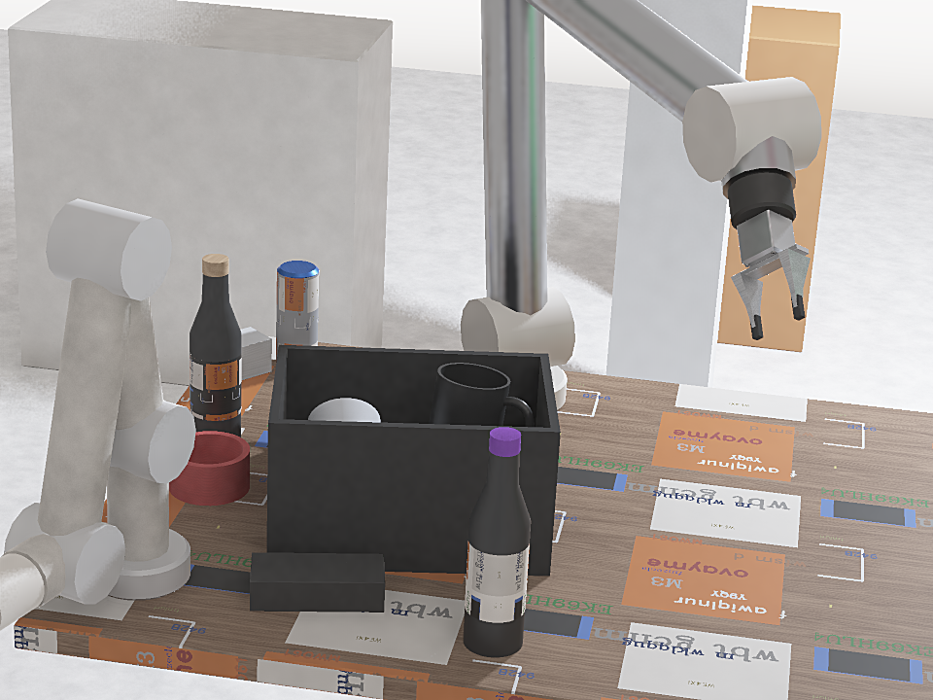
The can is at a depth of 8.6 ft.
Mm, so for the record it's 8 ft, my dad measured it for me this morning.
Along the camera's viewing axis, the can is 8 ft out.
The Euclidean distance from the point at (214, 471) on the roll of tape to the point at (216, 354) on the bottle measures 0.5 ft.
